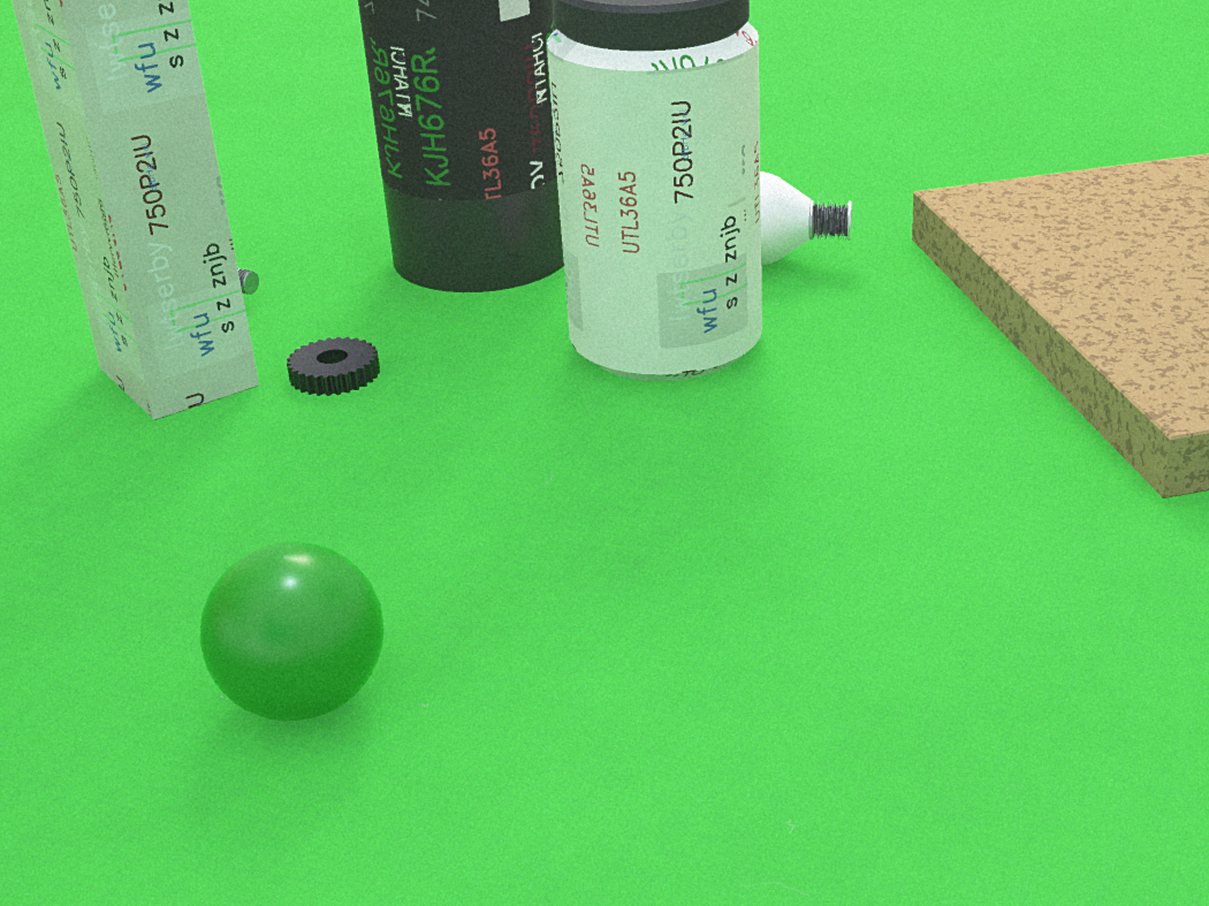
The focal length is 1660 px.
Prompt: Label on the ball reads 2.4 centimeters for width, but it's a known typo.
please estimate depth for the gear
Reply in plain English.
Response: The gear sits about 60.7 centimeters away.

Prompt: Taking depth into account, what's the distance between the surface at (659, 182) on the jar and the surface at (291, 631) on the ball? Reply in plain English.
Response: Looks like 21.7 centimeters.

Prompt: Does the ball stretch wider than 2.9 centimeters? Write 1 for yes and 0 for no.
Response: 1

